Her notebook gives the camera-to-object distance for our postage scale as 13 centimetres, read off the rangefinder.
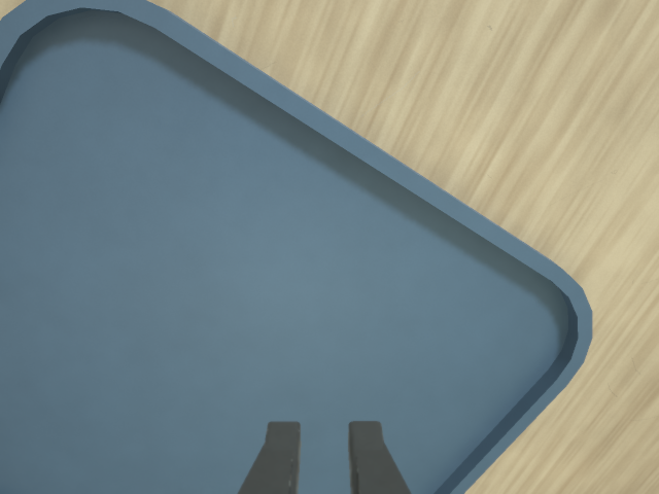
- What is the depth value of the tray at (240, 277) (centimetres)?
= 22.4
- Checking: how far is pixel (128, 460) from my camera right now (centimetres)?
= 26.1
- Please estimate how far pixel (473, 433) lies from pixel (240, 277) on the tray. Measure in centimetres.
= 16.4
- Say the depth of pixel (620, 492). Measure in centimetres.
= 29.9
